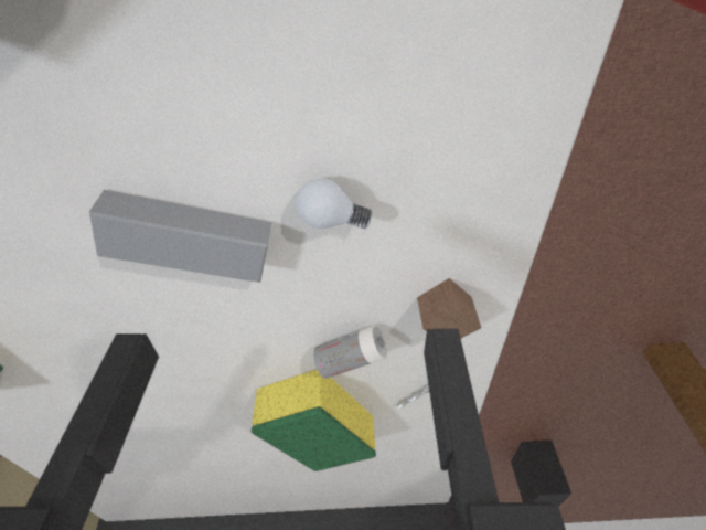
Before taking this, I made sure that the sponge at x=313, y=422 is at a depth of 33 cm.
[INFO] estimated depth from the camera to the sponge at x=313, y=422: 33 cm.
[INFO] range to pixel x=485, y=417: 235.8 cm.
